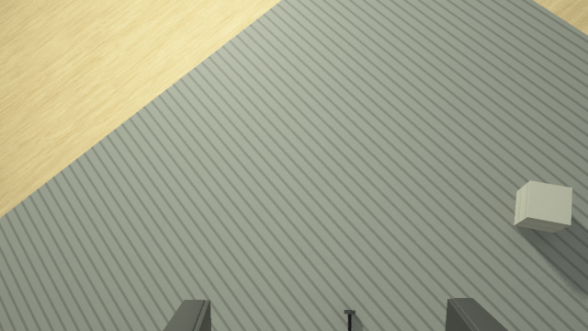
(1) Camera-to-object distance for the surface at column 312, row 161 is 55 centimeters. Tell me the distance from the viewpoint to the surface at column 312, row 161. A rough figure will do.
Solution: 55 centimeters
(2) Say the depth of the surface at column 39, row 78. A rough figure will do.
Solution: 206 centimeters
